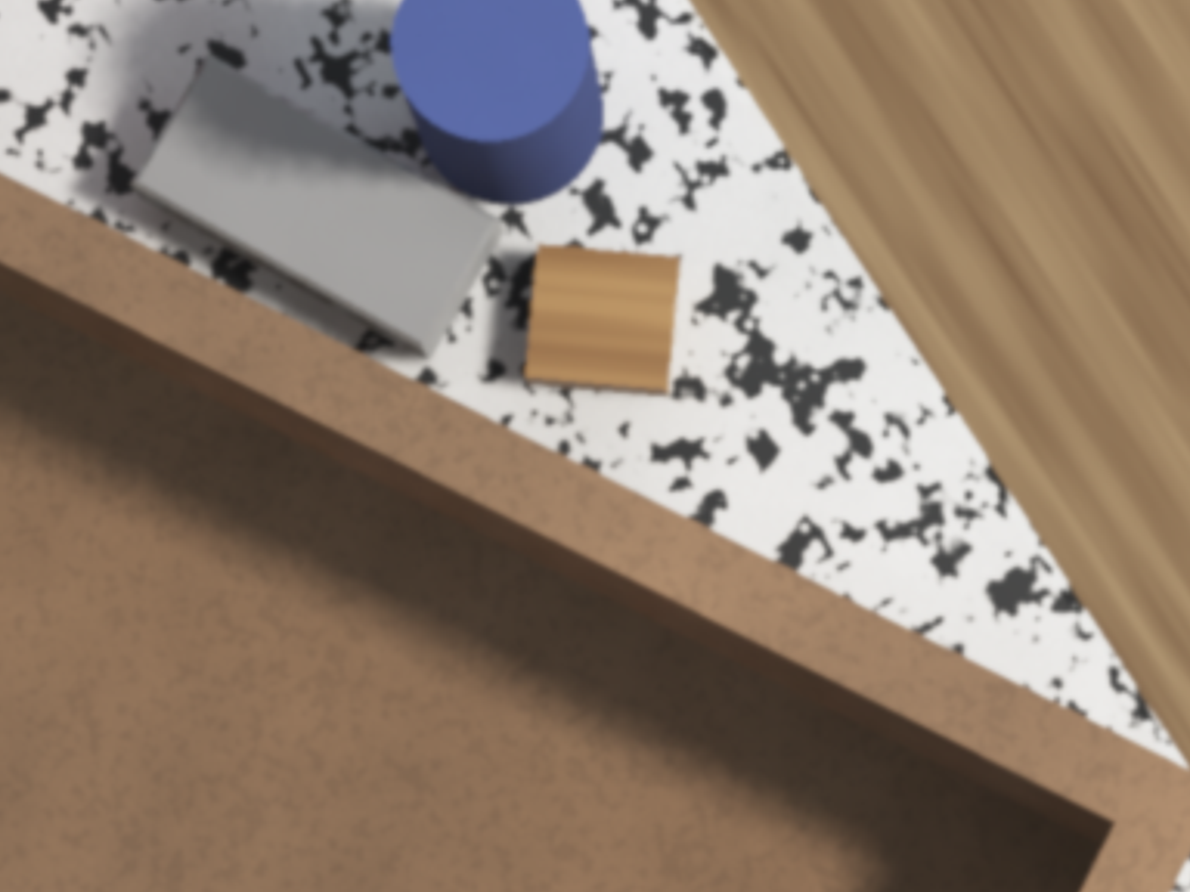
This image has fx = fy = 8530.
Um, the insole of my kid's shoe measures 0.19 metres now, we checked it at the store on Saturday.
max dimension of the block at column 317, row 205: 0.05 metres
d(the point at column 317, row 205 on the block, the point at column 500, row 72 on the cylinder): 0.07 metres
